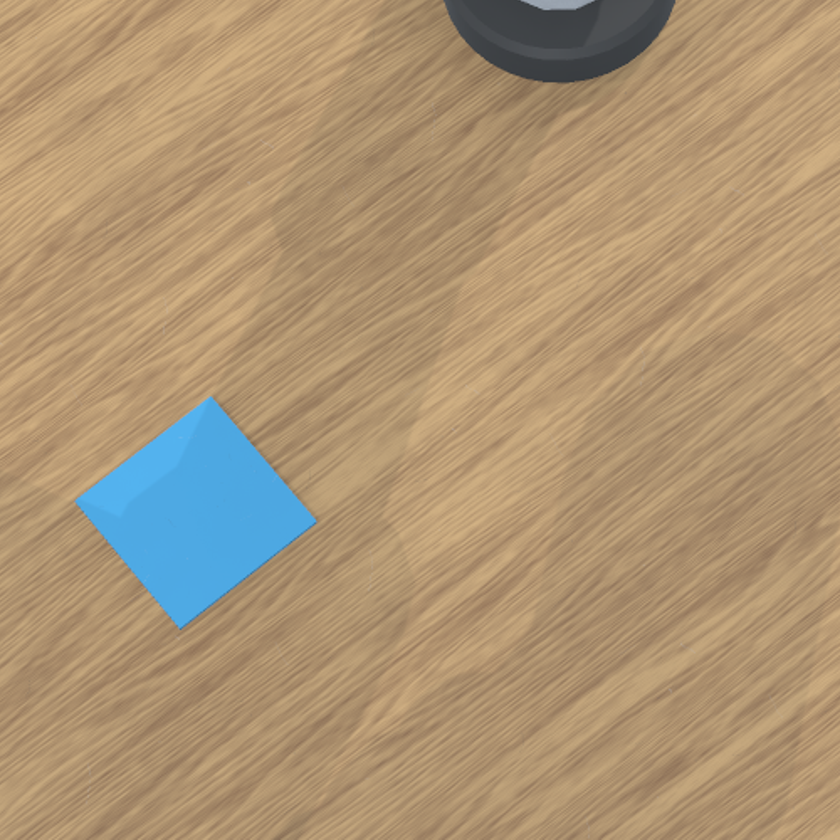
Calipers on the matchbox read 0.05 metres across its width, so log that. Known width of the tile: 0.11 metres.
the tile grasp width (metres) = 0.11
